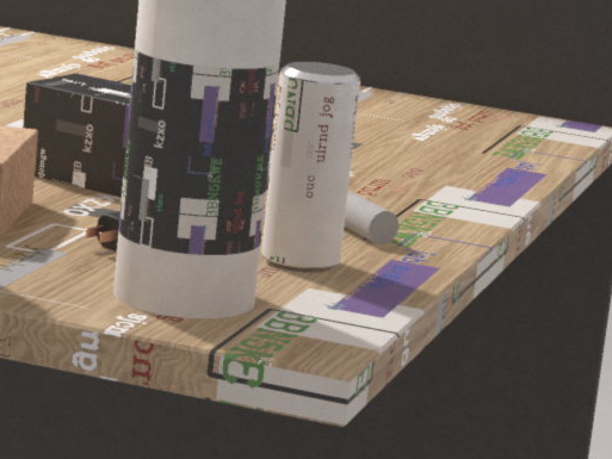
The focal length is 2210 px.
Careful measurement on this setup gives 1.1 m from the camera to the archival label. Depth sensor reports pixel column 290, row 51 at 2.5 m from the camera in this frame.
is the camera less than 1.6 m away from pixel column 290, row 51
Nope.

